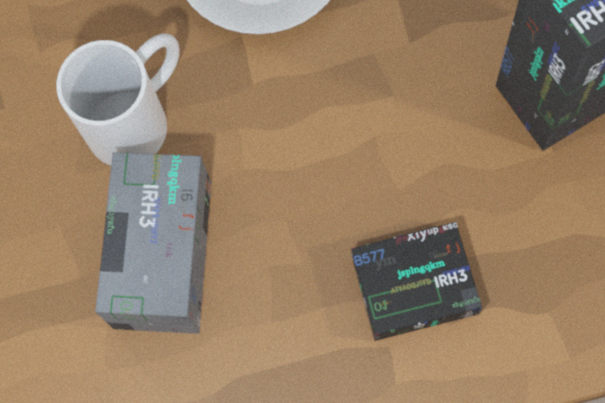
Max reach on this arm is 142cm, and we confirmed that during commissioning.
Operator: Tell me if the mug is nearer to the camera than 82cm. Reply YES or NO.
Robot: NO
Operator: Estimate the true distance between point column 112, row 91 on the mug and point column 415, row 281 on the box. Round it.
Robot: About 29cm
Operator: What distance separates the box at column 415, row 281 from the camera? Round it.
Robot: About 96cm
